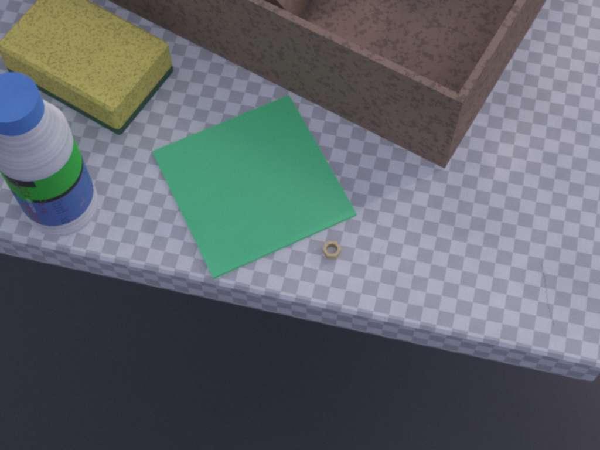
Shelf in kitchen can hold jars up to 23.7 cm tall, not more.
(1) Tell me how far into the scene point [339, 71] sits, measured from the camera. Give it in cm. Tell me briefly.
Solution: About 57.5 cm from the camera.
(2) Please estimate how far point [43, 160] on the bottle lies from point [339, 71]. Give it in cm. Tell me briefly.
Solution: About 18.2 cm, straight-line.
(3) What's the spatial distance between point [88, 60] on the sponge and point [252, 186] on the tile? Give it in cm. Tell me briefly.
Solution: Roughly 13 cm in a straight line.
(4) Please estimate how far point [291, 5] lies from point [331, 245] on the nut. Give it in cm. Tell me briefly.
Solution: About 15.7 cm apart.
